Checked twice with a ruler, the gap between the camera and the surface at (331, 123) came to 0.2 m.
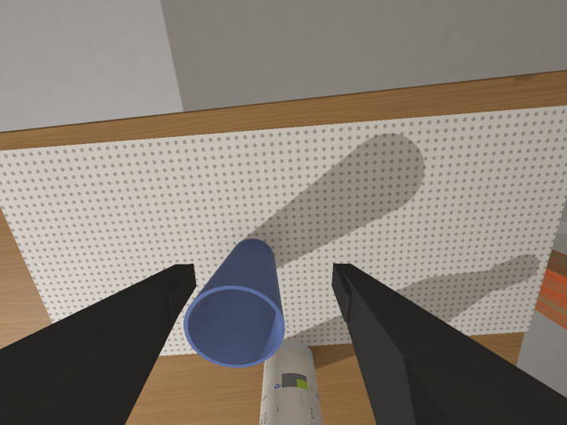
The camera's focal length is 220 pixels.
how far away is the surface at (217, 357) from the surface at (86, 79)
approximately 1.17 m
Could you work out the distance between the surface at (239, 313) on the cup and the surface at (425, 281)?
approximately 0.204 m
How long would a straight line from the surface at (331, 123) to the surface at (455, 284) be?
approximately 0.224 m
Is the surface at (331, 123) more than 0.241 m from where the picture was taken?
no
